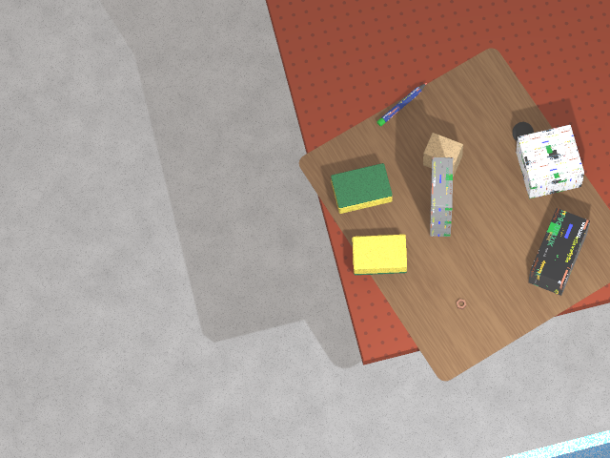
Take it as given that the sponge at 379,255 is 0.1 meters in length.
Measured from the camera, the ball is 4.41 meters away.
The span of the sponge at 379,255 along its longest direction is 0.1 meters.
